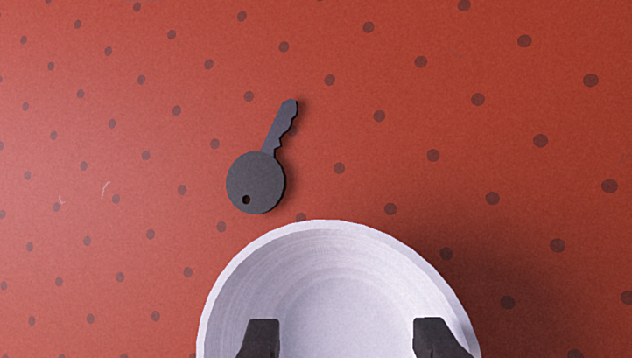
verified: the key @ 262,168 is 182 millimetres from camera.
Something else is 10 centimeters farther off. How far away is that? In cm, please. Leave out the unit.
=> 28.2
